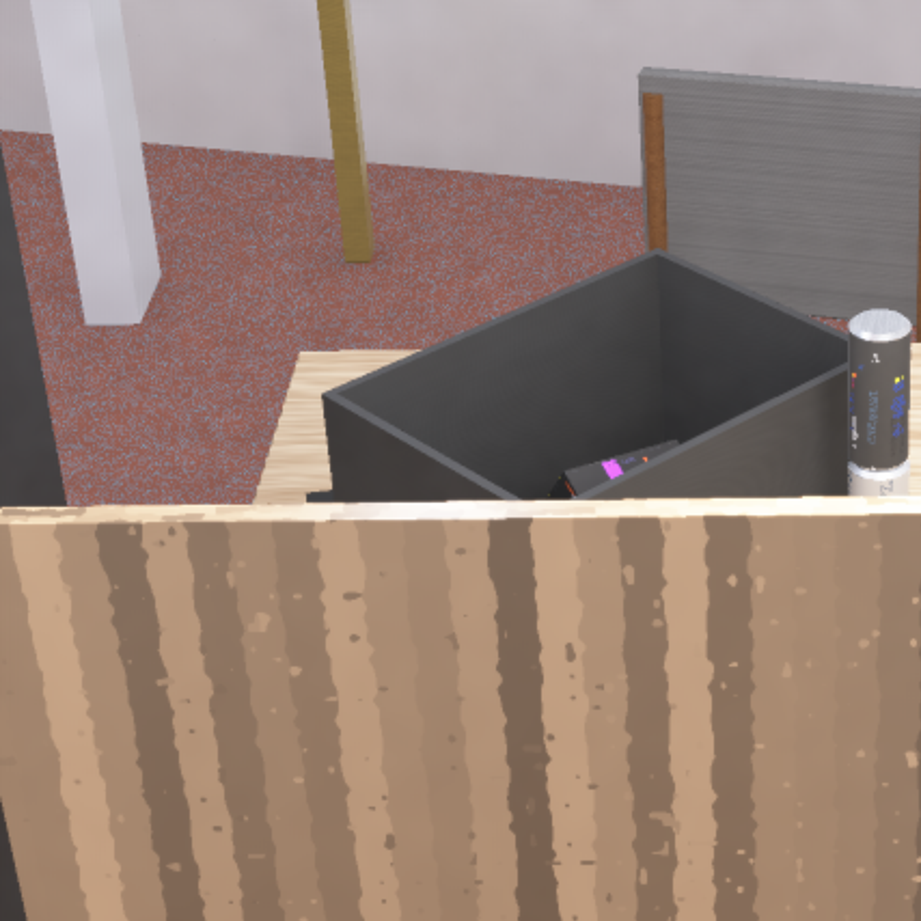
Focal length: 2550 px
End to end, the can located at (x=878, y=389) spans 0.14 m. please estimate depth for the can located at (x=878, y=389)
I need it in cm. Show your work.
Real size = 14.0 cm, as given
Opposite edges: (880, 309), (880, 471)
Apparent size = 471 - 309 = 162 px
Depth = focal length * real size / apparent size = 2550 * 14.0 / 162 = 220.4 cm
